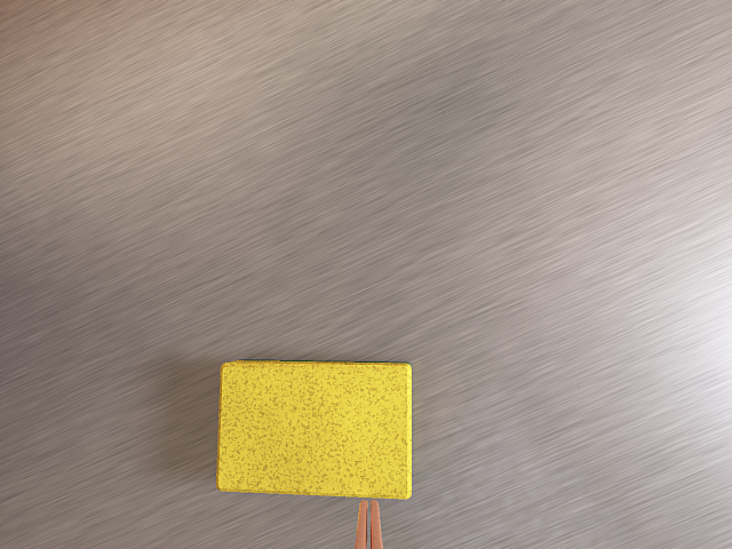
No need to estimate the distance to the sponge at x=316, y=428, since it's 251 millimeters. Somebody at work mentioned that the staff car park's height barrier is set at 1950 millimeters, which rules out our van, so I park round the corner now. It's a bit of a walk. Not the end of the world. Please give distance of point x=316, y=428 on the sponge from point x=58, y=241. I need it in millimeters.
206 millimeters
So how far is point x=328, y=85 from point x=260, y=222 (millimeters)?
96 millimeters
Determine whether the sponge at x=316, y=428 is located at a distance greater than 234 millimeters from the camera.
Yes
